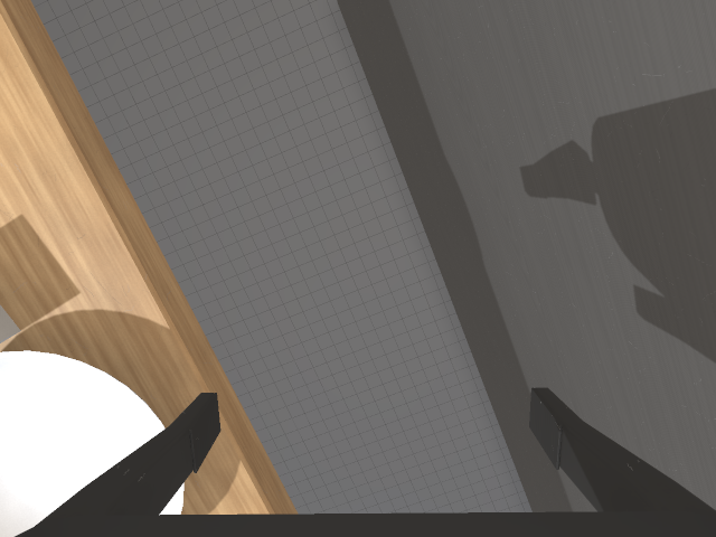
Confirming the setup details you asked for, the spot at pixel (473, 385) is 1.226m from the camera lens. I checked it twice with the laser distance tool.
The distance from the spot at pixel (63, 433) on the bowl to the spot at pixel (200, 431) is 0.206m.
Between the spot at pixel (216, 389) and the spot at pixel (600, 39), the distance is 0.27m.
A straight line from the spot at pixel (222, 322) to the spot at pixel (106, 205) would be 0.98m long.
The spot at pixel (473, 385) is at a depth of 1.226m.
